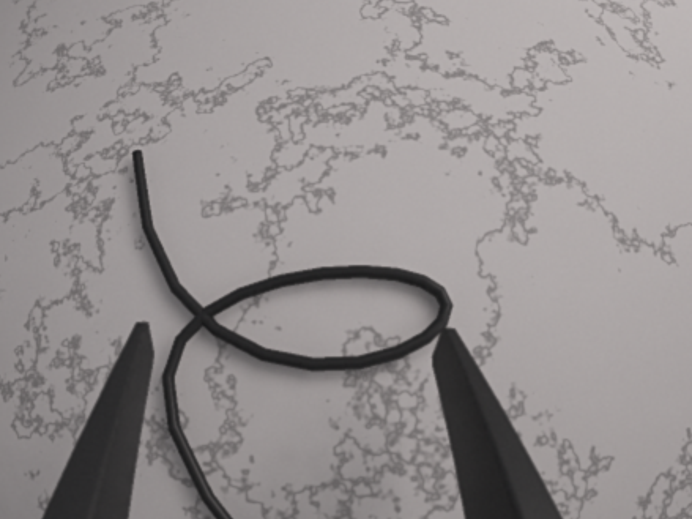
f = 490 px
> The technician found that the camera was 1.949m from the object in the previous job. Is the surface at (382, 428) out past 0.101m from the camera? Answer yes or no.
yes
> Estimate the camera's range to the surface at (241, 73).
about 0.204m
